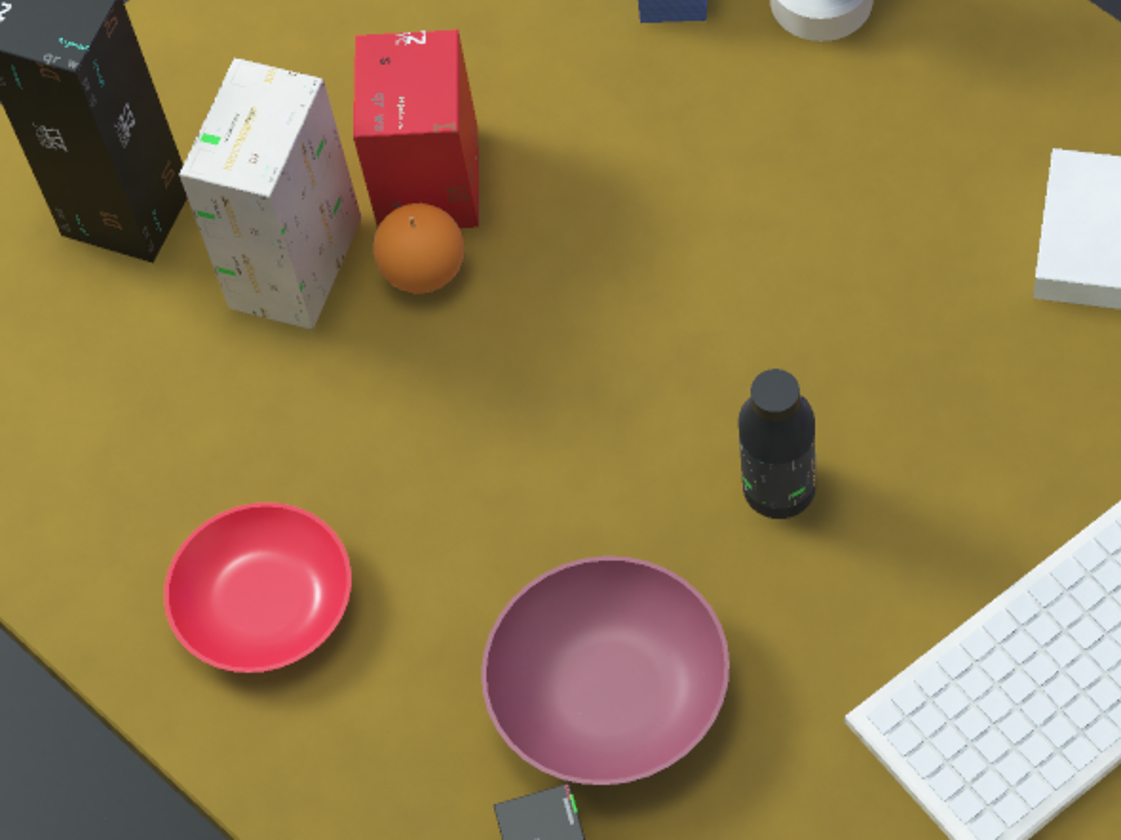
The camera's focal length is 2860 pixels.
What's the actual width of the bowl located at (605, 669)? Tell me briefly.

It measures about 15 centimetres.

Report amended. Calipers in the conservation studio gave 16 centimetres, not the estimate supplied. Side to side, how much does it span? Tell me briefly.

Based on your figure, 16 centimetres.

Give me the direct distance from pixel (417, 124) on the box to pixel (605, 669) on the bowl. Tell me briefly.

39 centimetres

